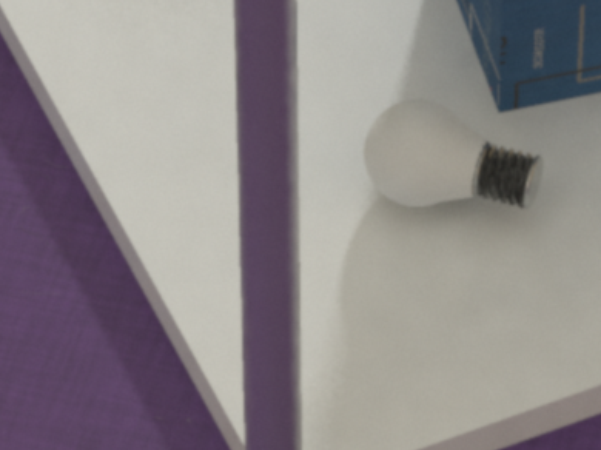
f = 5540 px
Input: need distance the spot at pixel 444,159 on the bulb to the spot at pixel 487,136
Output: Around 0.04 m.
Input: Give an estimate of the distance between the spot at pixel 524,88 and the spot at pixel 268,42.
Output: Around 0.26 m.
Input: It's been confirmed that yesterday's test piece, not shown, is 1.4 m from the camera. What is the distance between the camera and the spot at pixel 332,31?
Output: Around 1.69 m.
